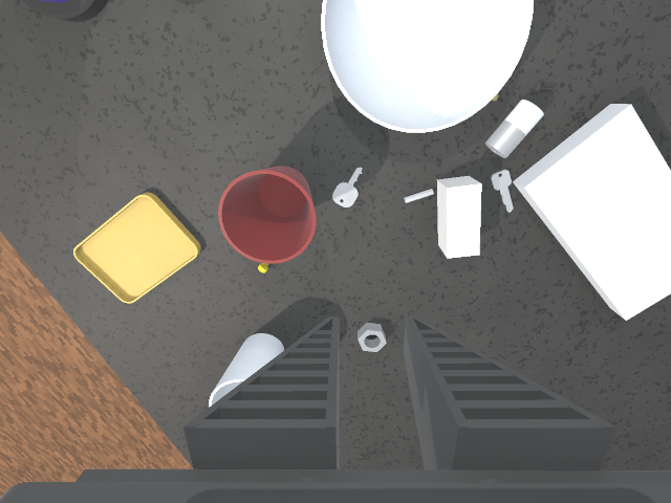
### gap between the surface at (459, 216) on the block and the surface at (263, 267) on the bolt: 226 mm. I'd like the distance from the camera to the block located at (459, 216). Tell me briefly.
The camera is 364 mm from the block located at (459, 216).

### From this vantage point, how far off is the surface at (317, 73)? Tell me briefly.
That's 349 mm.

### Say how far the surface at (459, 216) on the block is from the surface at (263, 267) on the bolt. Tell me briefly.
I get 226 mm.

